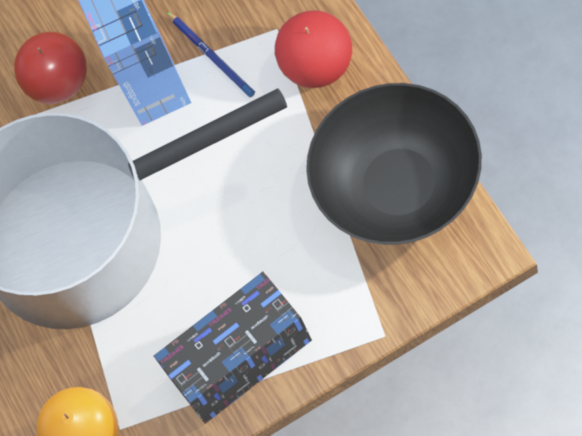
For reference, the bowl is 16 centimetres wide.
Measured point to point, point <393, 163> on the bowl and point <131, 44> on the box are 27 centimetres apart.
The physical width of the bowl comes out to 16 centimetres.
